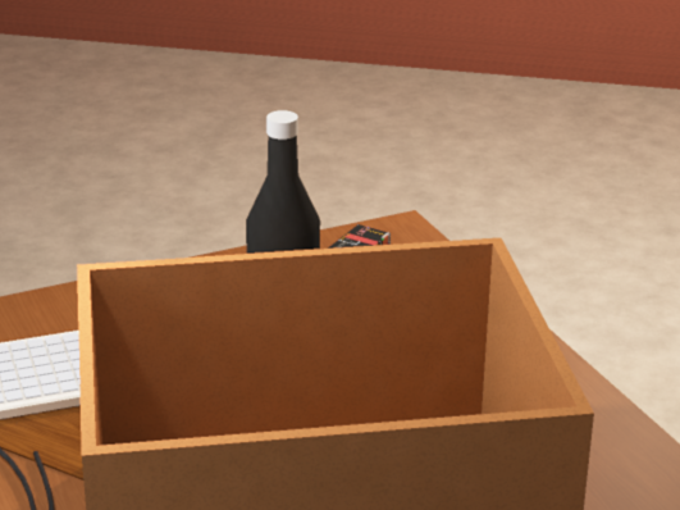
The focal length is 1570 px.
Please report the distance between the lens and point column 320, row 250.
Around 147 centimetres.
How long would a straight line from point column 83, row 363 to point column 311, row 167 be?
Around 232 centimetres.
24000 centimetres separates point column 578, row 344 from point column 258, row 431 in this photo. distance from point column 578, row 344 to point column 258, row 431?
24000 centimetres can't be right. It looks like about 147 centimetres.
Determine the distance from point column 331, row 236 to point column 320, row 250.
Estimated: 50 centimetres.
